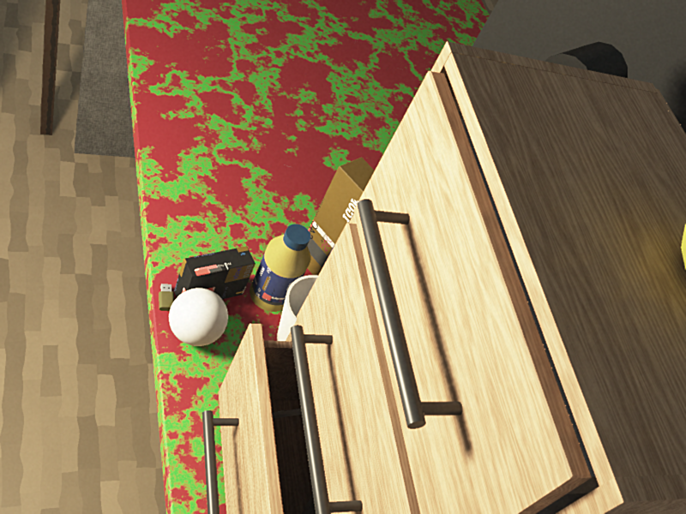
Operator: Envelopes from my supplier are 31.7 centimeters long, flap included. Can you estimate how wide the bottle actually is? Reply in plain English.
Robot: The width across the bottle works out to 5.1 centimeters.
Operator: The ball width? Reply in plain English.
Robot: Measured across, the ball comes to 6.5 centimeters.
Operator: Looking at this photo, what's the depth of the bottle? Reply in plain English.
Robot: The bottle is at a depth of 86.6 centimeters.
